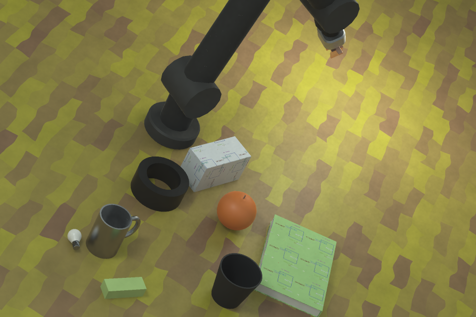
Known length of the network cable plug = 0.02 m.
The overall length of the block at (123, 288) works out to 0.09 m.
